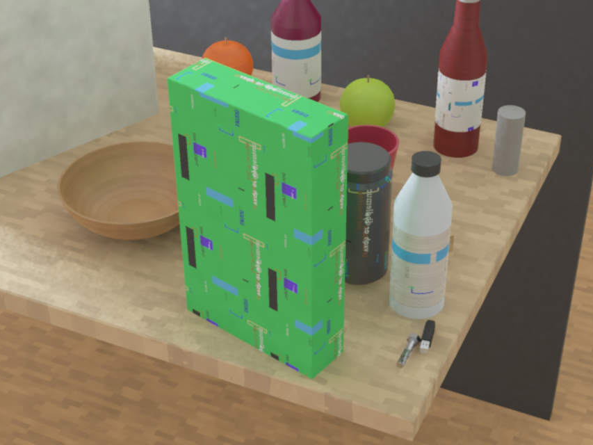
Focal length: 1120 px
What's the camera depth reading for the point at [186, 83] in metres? About 1.049 m.
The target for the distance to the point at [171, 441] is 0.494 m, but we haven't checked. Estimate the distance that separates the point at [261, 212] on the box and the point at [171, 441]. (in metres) About 1.222 m.
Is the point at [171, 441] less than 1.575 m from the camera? No.
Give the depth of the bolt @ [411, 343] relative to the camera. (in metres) About 1.164 m.
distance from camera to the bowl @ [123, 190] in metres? About 1.402 m.
